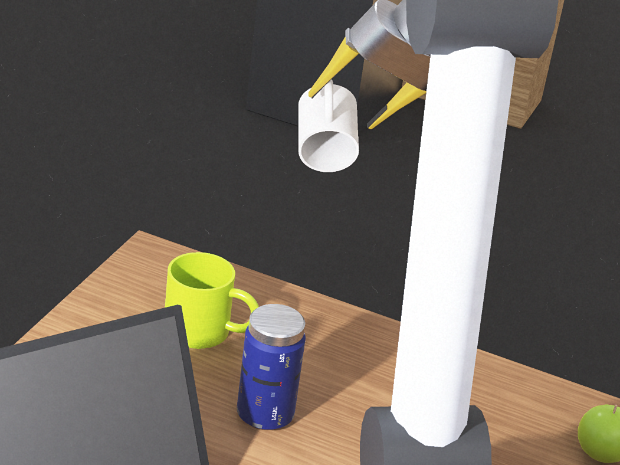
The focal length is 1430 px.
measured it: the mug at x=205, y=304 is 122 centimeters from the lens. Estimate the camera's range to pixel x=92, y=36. 302 centimeters
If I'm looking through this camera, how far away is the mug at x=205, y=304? 122 centimeters
